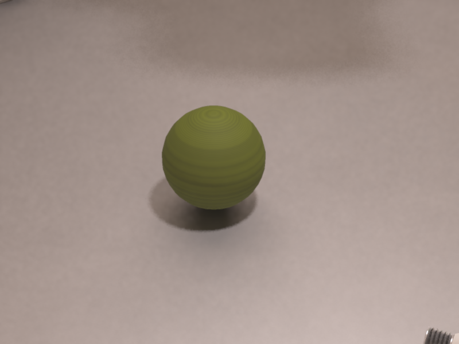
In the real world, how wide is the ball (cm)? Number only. 5.5
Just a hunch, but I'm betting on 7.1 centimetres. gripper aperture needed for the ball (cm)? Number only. 5.5
